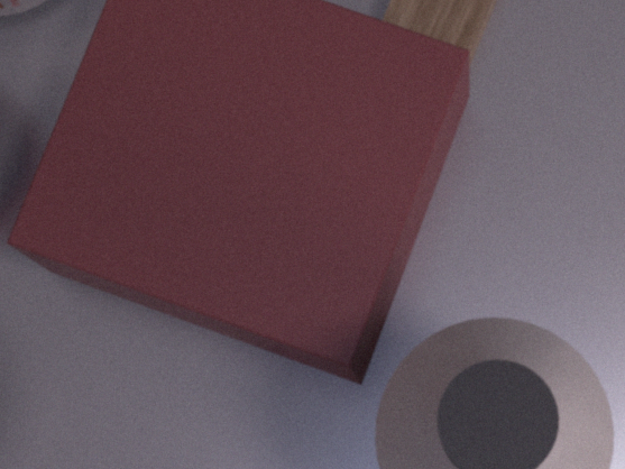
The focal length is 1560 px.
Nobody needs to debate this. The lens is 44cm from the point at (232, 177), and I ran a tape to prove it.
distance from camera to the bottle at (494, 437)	32cm
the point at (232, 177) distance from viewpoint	44cm
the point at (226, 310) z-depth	43cm
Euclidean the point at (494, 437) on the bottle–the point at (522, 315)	16cm
